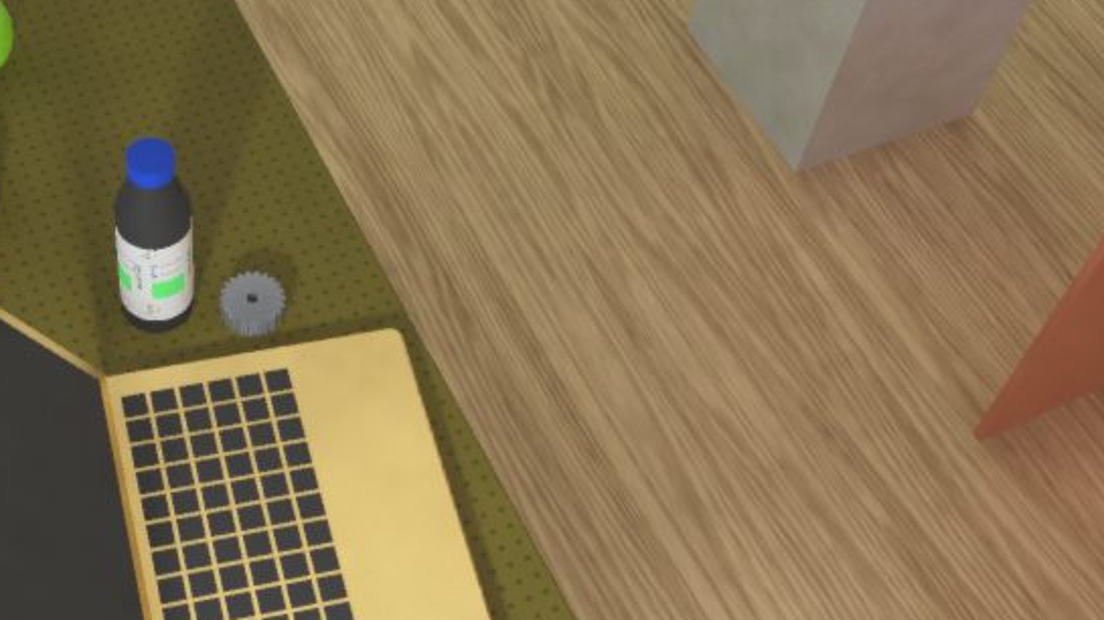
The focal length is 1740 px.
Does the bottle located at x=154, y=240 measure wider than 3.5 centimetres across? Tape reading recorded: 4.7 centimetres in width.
Yep
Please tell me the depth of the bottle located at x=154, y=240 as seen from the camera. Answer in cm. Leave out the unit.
108.6
